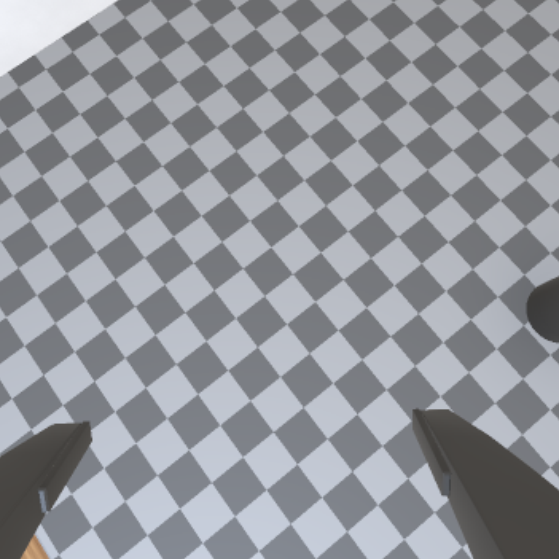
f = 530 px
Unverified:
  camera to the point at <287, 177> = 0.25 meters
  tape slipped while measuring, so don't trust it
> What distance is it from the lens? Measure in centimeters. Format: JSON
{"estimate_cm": 30.5}
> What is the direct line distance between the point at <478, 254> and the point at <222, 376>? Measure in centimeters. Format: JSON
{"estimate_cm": 15.5}
